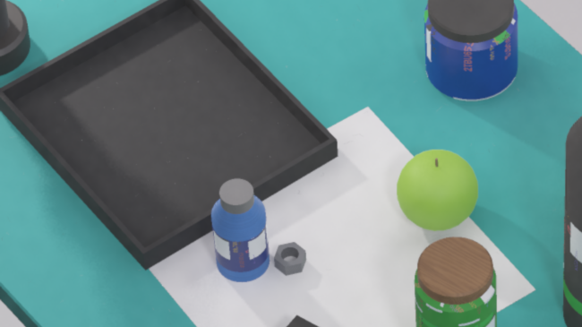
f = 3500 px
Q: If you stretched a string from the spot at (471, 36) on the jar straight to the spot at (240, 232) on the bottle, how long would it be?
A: around 0.29 m
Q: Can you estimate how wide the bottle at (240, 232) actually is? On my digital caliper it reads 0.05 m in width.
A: 0.05 m
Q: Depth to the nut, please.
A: around 3.39 m
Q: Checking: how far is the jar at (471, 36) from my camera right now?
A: around 3.45 m
